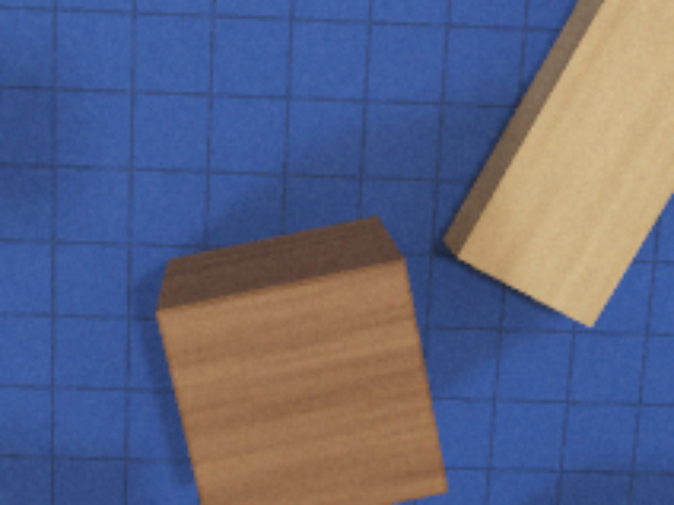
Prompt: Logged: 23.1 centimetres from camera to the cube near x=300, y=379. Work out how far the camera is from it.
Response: 23.1 centimetres

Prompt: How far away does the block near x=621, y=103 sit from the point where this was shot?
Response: ~25.3 centimetres

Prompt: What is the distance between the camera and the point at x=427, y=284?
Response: ~27.7 centimetres

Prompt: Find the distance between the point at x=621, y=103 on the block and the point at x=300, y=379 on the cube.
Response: ~8.5 centimetres

